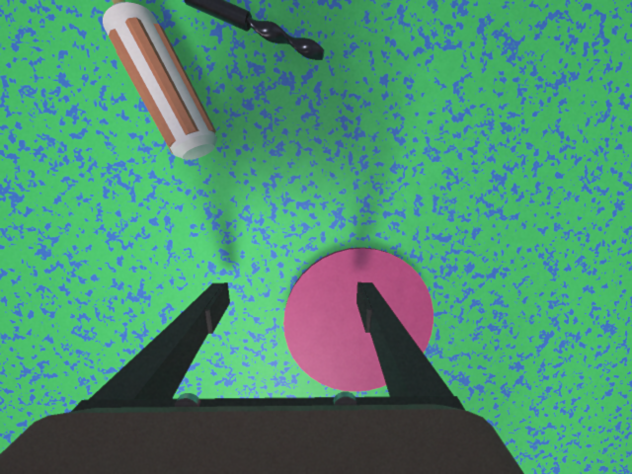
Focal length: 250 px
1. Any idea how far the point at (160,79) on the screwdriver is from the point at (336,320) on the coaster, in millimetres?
145 millimetres.
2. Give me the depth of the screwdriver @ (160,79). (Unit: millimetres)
106 millimetres.
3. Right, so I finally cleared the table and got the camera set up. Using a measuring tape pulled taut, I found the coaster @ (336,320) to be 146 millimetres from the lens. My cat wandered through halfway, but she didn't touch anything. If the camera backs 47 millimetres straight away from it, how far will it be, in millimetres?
193 millimetres.
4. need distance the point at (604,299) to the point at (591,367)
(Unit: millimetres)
47 millimetres.
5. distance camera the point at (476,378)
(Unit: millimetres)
160 millimetres.
